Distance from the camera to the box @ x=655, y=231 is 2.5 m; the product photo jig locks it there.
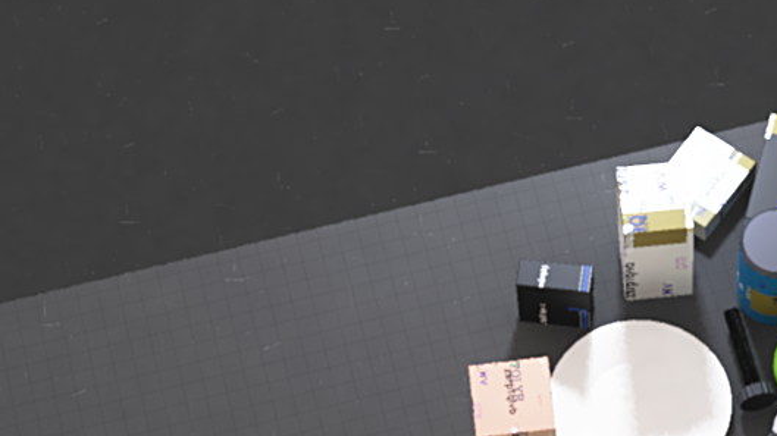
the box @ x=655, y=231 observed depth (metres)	2.5
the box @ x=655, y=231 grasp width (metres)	0.06
